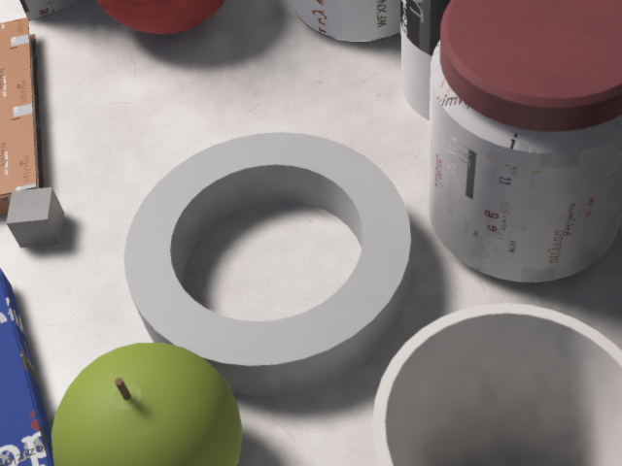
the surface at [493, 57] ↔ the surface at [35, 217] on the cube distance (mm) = 201
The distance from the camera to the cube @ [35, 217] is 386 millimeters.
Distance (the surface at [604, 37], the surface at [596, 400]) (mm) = 125
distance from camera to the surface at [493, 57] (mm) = 299
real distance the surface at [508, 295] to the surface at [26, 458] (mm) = 190
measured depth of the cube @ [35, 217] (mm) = 386
